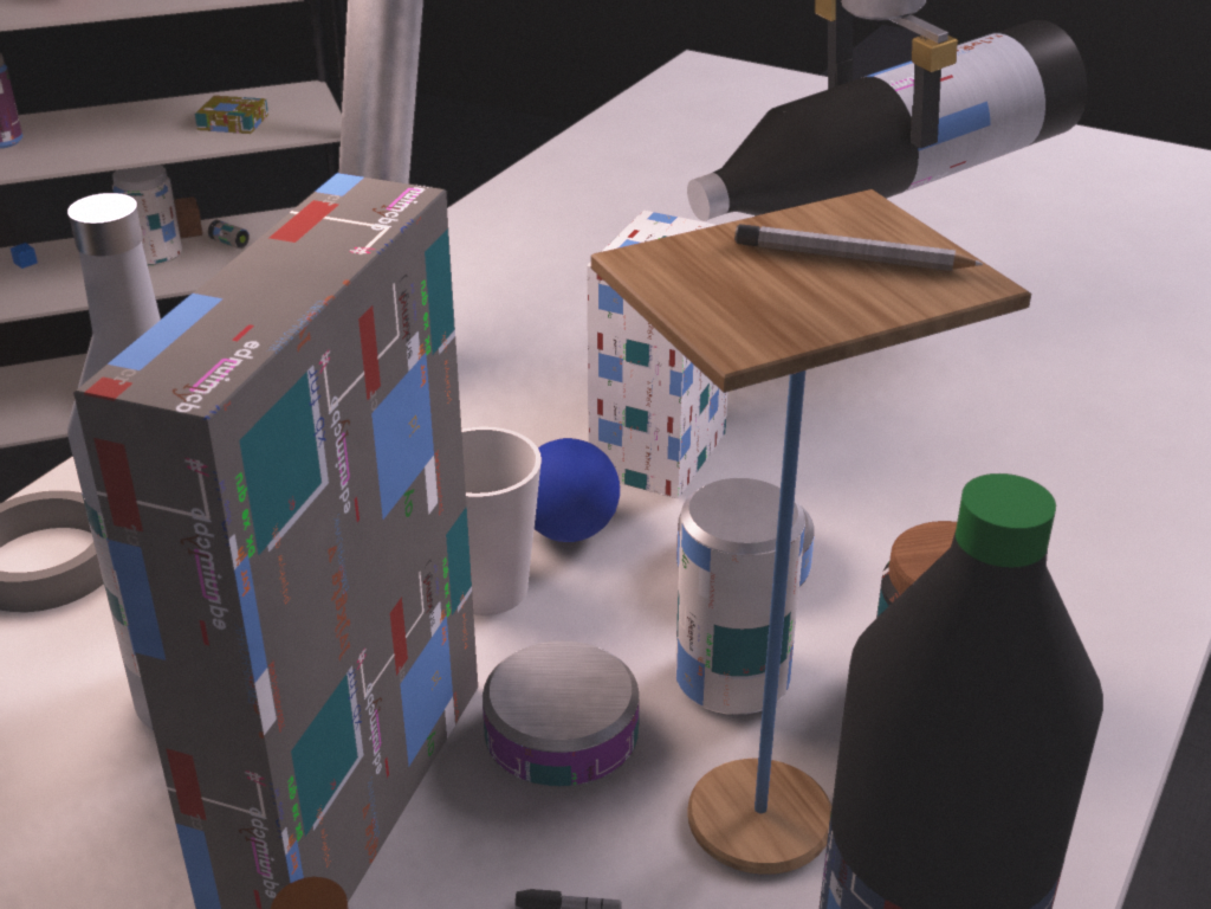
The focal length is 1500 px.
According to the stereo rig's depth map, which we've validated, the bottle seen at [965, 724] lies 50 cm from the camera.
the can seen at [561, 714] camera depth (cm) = 80.3
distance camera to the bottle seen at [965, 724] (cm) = 50
